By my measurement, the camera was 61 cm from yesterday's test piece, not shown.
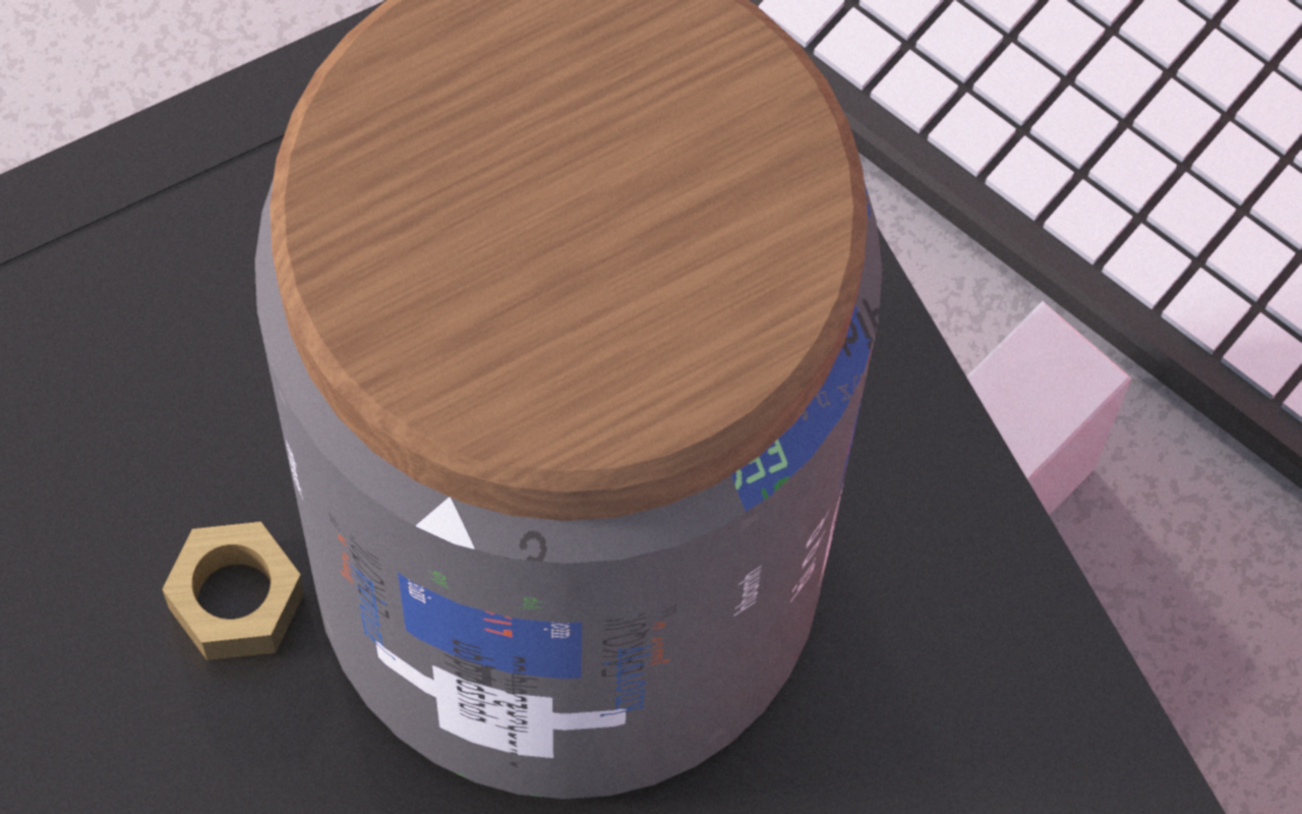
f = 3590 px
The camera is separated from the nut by 58.4 cm.
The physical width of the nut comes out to 2.2 cm.
